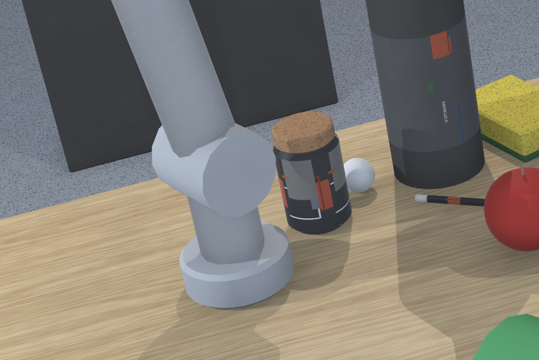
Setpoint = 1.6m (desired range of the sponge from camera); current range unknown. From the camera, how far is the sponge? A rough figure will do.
1.4m from the camera.
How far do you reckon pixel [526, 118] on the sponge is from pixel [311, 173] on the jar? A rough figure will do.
~0.2m
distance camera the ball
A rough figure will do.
Depth: 1.4m.
